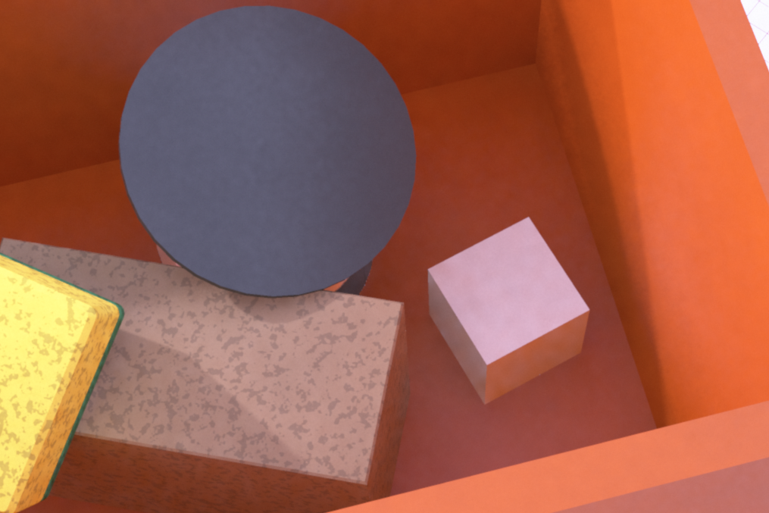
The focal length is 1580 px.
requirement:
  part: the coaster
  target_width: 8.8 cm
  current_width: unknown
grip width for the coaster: 10.2 cm.
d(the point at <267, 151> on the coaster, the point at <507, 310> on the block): 11.2 cm.
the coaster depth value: 54 cm.
